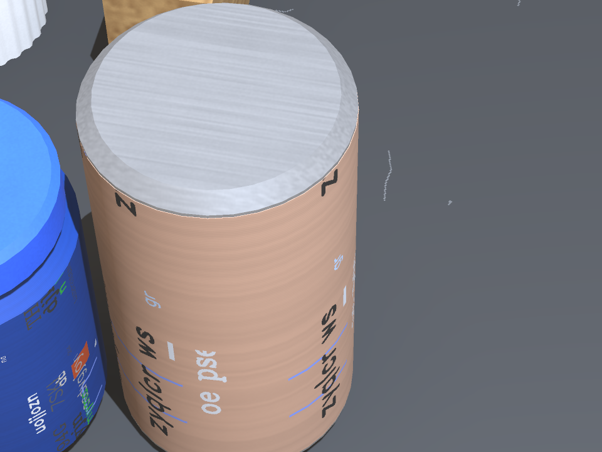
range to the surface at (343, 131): 394 mm.
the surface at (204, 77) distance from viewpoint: 402 mm.
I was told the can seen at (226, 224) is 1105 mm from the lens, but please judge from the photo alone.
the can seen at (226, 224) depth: 385 mm.
